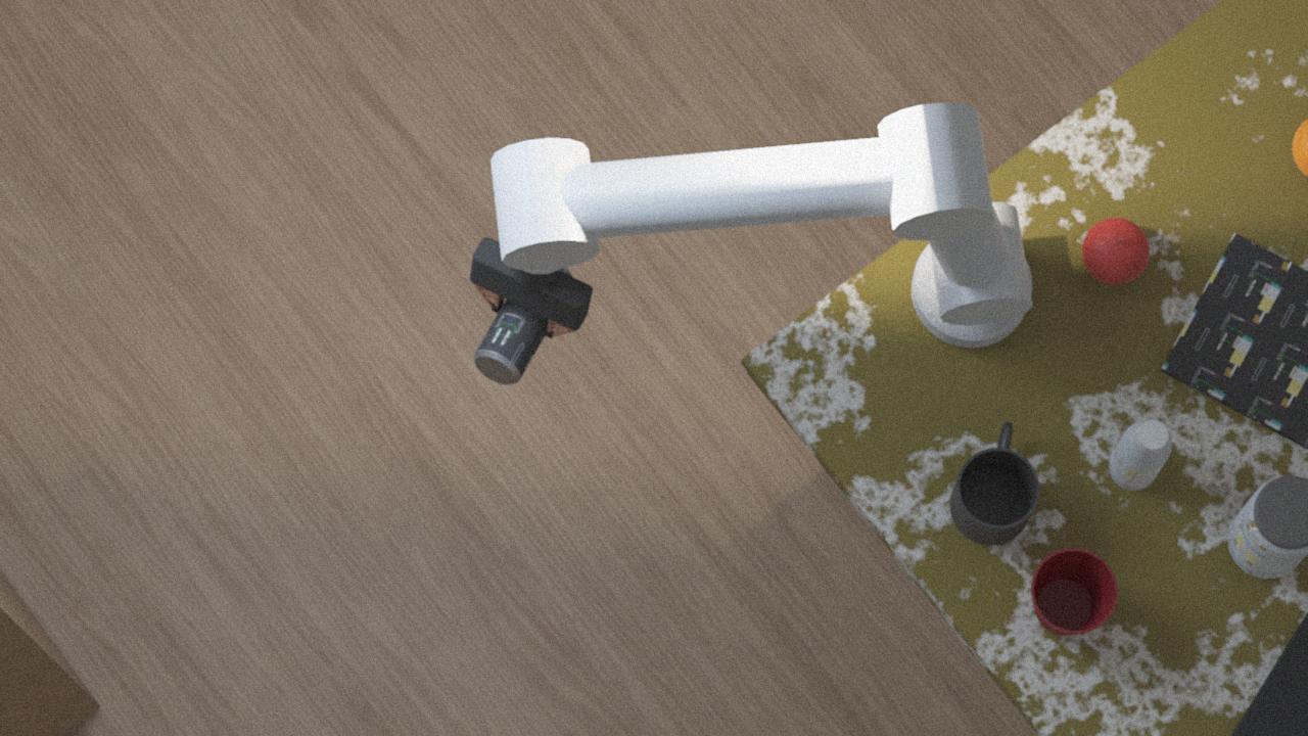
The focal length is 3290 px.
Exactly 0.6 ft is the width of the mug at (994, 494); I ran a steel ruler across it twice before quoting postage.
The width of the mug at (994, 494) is 0.6 ft.
